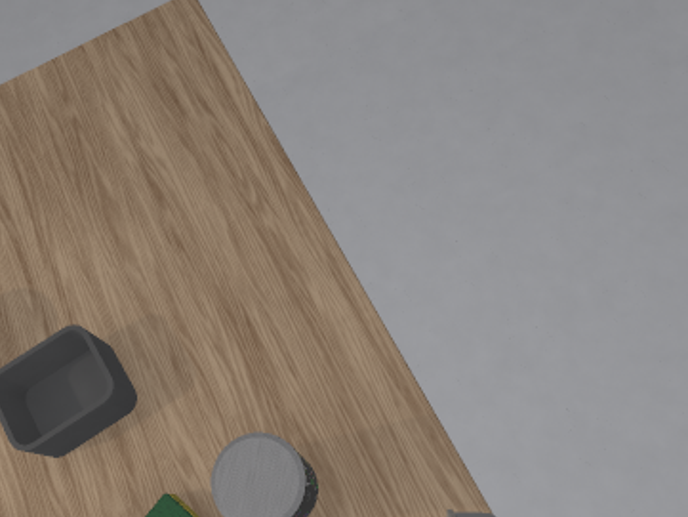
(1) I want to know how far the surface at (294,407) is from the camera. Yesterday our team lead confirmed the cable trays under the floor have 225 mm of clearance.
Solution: 525 mm
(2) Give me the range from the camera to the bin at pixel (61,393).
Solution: 532 mm
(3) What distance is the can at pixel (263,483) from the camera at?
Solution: 383 mm
